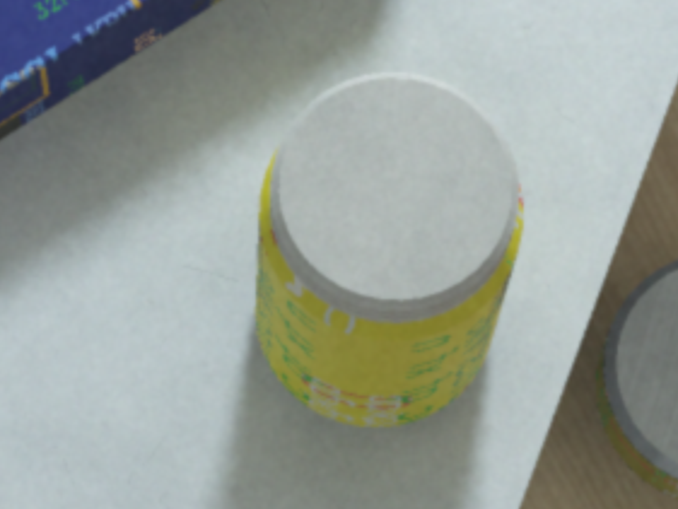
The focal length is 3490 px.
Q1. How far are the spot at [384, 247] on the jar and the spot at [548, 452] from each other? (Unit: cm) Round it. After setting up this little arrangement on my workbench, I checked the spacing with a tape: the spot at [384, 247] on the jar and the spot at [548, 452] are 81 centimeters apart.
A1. 81 centimeters

